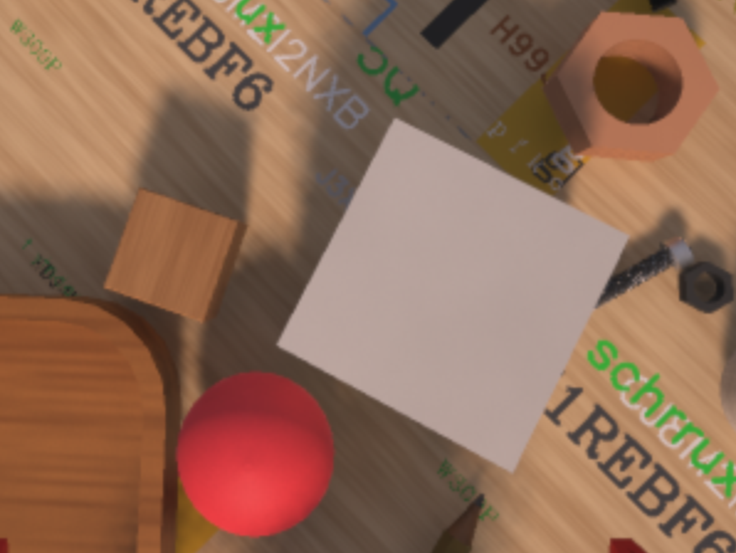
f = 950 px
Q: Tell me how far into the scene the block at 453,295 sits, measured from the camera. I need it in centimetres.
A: About 22.8cm.
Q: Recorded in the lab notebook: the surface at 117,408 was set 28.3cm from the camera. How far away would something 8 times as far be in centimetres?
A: 226.4cm.
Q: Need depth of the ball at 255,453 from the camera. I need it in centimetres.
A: About 24.5cm.
